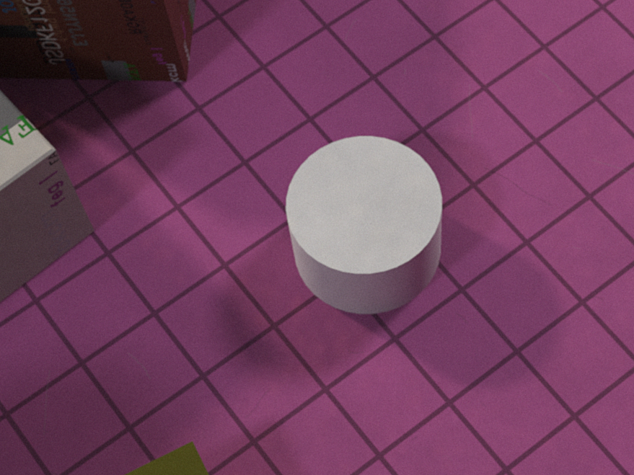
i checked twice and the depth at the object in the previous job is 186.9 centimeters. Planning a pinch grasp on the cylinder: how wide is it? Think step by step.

Distance from the camera: about 39.9 cm
Opposite edges: (288, 225), (441, 225)
Apparent size = 441 - 288 = 153 px
Focal length: about 1350 px
Actual size = distance from the camera * apparent size / focal length = 39.9 * 153 / 1350 = 4.5 cm
